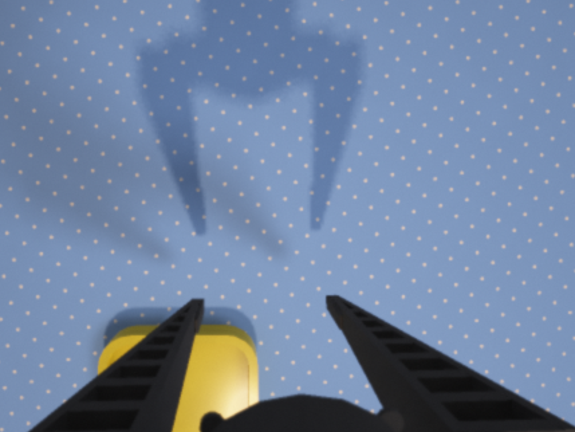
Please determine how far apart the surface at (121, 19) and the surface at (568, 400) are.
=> approximately 37.3 centimeters
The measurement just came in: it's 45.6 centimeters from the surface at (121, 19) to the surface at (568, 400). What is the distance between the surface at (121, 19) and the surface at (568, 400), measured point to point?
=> 45.6 centimeters
